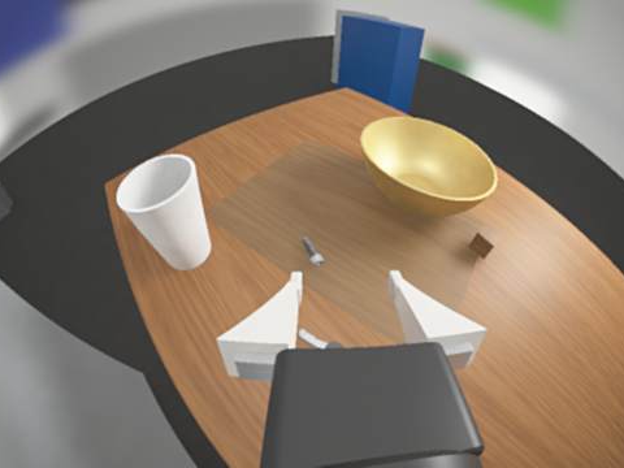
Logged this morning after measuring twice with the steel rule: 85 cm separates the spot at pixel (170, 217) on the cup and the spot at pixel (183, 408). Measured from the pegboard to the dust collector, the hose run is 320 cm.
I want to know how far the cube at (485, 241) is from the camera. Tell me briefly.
Depth: 27.4 cm.
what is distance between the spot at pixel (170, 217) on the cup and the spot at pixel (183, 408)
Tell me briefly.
85 cm
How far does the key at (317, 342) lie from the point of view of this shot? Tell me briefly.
Depth: 22.6 cm.
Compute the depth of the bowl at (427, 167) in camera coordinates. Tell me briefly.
38.4 cm.
